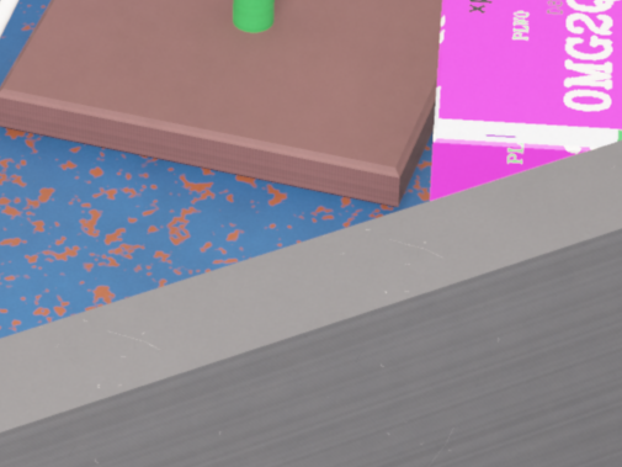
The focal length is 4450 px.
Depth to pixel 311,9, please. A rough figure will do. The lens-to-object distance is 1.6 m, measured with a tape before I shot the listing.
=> 1.6 m
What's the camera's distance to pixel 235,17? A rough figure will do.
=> Around 1.6 m
